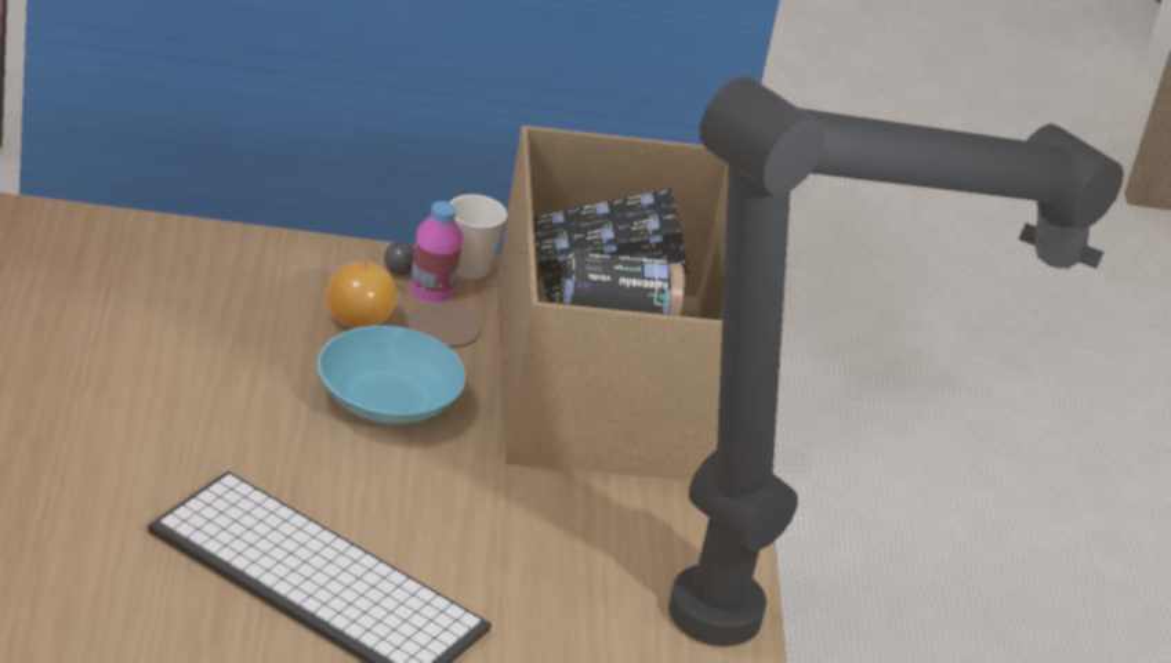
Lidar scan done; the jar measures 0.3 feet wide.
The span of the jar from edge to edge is 0.3 feet.
